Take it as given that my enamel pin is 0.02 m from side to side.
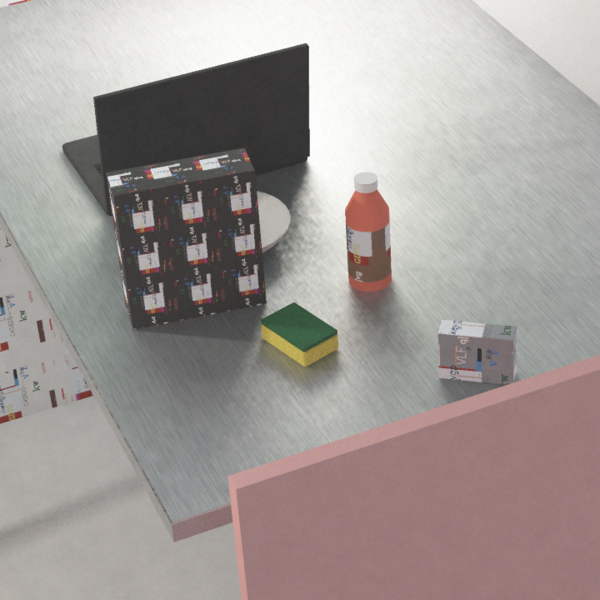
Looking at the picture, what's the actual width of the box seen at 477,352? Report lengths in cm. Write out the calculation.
Distance ≈ 208.3 cm
Edge pixels: (438, 348), (516, 356)
Size in pixels = √((516 - 438)² + (356 - 348)²) = 78 px
Focal length ≈ 1750 px
Real size = distance × size in pixels / focal length = 208.3 × 78 / 1750 = 9.3 cm
